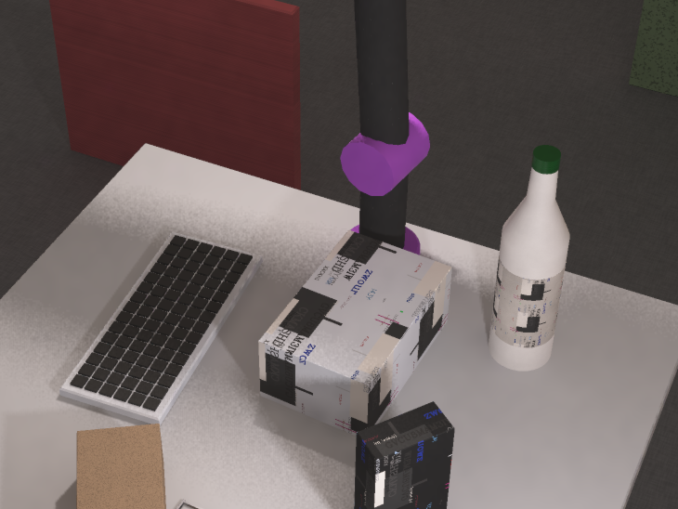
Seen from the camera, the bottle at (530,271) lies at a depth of 1.56 metres.
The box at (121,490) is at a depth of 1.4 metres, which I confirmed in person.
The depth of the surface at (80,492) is 1.4 metres.
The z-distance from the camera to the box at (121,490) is 1.4 metres.
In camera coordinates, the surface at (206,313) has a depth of 1.66 metres.
